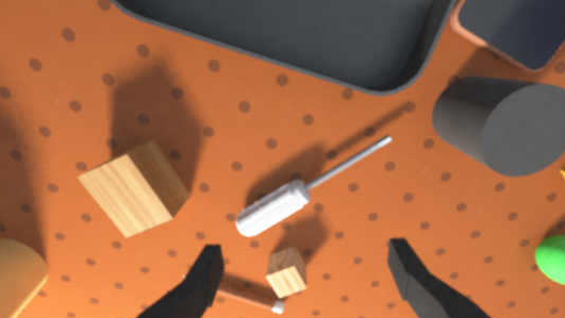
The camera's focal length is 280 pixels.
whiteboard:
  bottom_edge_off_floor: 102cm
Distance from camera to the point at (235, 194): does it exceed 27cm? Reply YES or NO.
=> NO
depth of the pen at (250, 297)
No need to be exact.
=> 26cm
